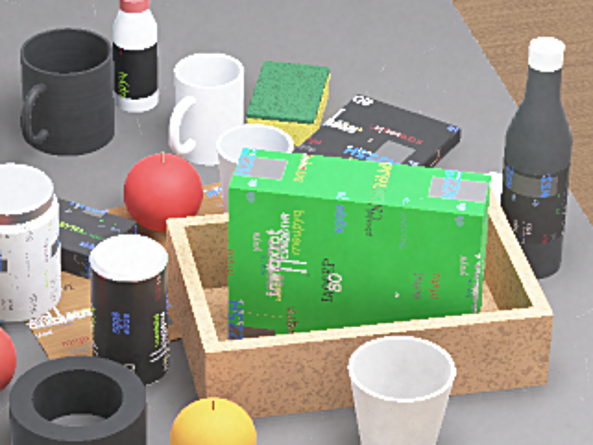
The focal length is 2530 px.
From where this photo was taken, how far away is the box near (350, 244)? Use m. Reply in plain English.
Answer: 2.16 m, roughly.
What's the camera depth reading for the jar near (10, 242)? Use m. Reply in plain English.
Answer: It's 2.2 m away.
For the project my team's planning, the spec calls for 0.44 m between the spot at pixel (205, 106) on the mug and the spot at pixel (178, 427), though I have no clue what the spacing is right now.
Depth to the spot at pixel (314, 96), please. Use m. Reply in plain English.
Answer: Approximately 2.52 m.
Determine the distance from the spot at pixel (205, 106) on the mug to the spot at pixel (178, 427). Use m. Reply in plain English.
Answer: Estimated: 0.47 m.
